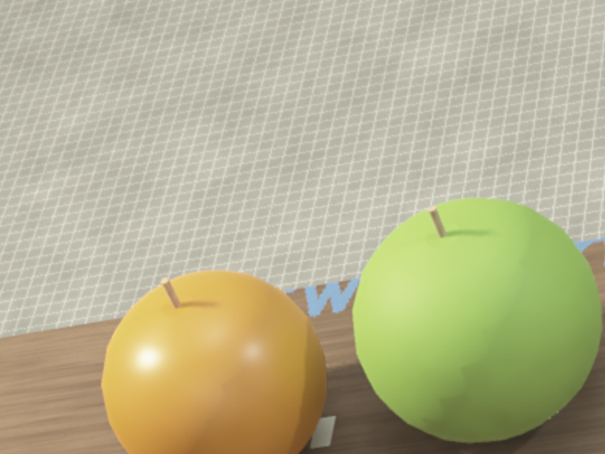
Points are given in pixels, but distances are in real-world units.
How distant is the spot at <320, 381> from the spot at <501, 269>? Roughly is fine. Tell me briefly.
Approximately 3 inches.

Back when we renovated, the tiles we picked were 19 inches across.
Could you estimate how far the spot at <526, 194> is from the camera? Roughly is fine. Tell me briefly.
Roughly 78 inches.

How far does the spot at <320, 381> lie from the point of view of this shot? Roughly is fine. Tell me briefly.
Around 30 inches.

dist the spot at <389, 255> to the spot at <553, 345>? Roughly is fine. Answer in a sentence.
I get 2 inches.

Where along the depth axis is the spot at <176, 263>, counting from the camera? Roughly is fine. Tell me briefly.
Somewhere near 81 inches.

